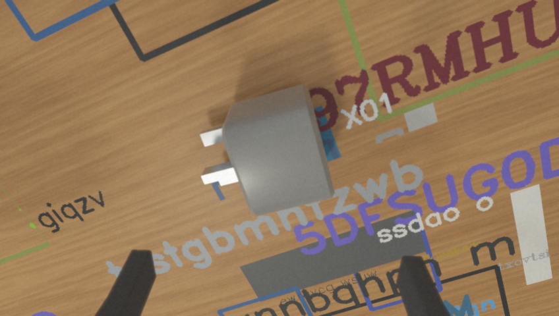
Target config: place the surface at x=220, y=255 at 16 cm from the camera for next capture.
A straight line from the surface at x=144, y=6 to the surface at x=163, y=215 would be 11 cm long.
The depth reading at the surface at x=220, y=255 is 22 cm.
